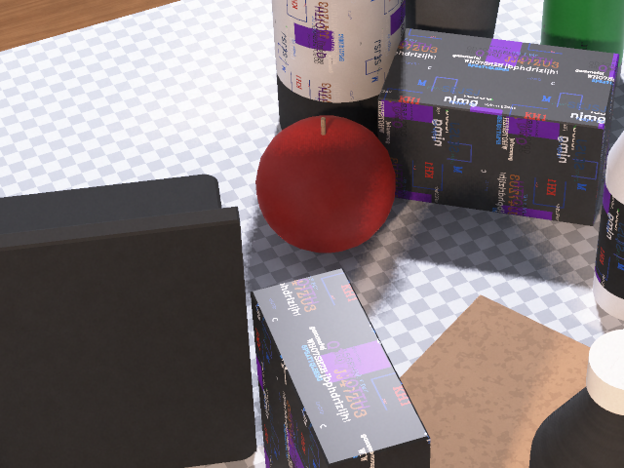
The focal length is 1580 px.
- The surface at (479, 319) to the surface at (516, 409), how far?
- around 0.062 m
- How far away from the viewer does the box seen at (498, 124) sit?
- around 0.843 m
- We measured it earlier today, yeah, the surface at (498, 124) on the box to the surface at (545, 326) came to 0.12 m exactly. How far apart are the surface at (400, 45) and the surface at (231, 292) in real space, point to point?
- around 0.295 m
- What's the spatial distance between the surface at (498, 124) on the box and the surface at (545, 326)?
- 0.12 m
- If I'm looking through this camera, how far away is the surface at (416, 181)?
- around 0.884 m
